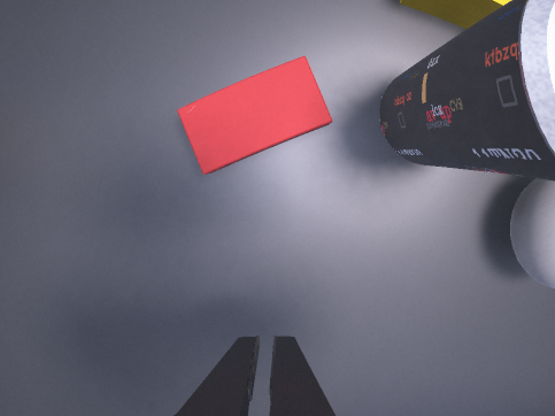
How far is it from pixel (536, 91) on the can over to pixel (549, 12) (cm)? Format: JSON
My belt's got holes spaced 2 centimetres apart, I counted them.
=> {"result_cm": 1.8}
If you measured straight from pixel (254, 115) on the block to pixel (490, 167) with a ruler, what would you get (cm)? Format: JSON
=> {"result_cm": 10.6}
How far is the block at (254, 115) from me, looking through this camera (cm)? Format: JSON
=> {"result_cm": 16.8}
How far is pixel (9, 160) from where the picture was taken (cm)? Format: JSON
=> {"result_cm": 19.7}
